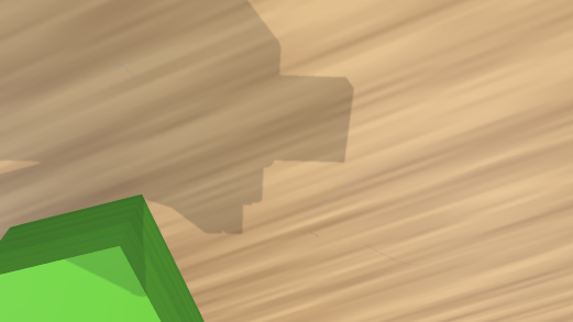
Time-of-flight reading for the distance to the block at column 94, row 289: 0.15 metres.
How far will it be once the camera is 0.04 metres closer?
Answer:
0.11 metres
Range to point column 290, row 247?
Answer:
0.18 metres
